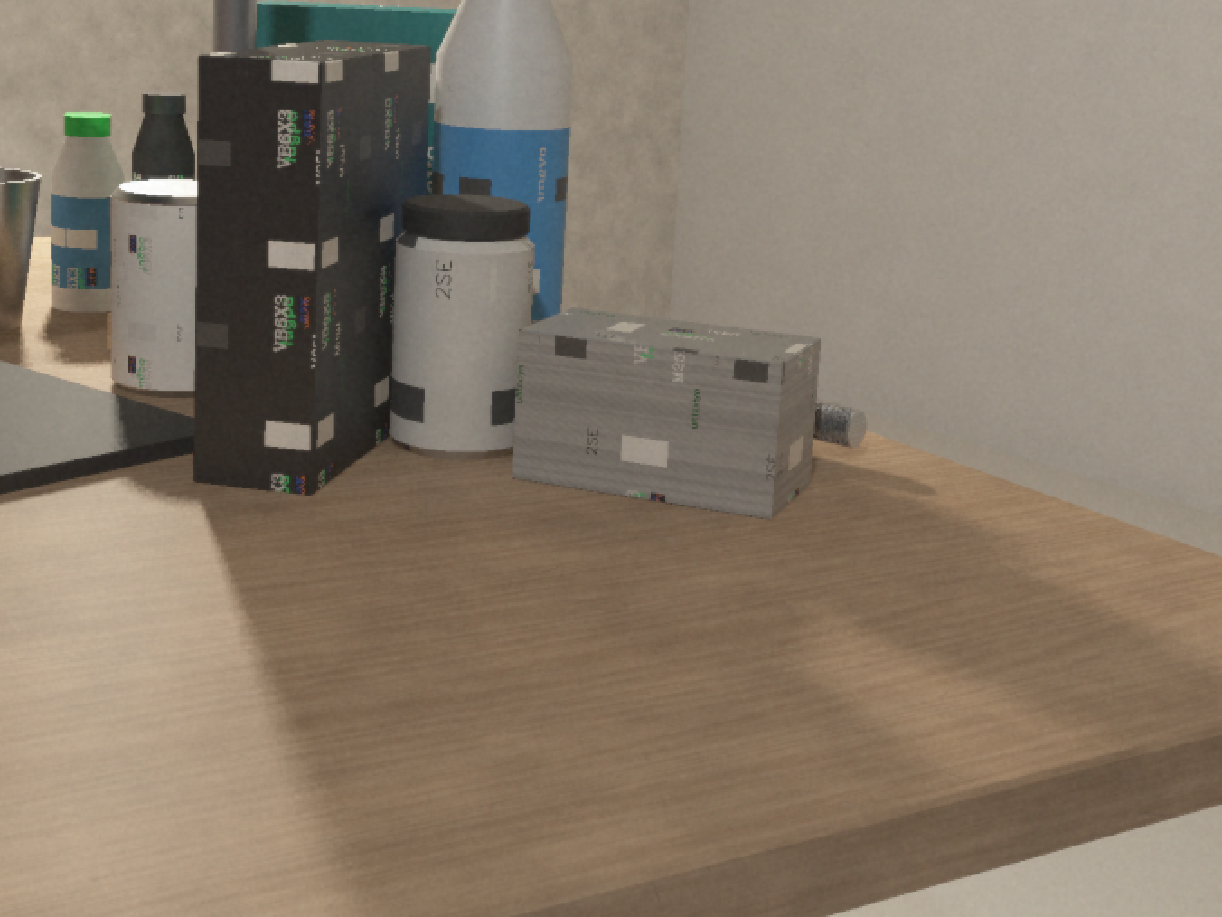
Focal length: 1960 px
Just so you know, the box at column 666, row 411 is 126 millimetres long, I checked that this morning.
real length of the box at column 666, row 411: 126 millimetres
